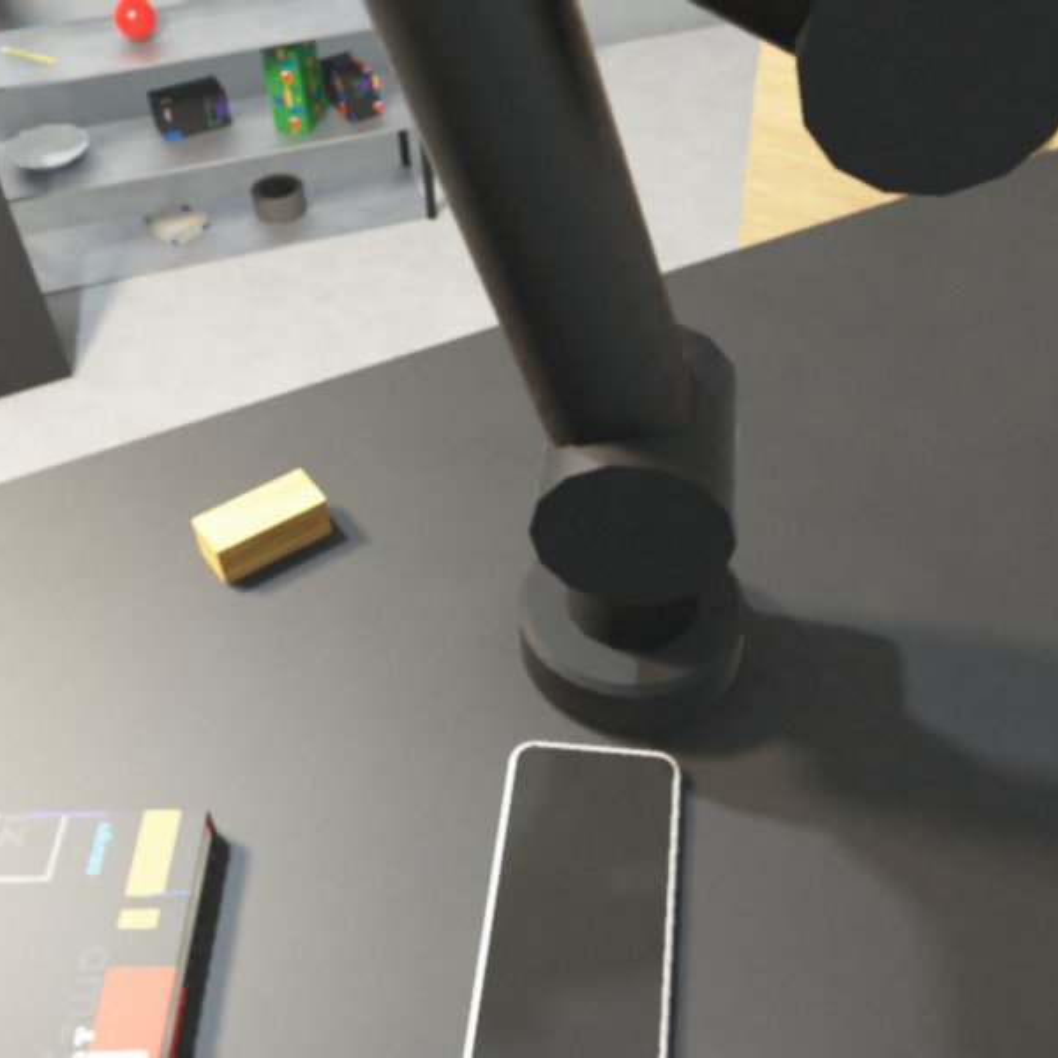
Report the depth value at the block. 643 millimetres
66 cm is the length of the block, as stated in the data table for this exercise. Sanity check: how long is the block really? It looks closer to 66 millimetres, so I'd double-check that 66 cm.
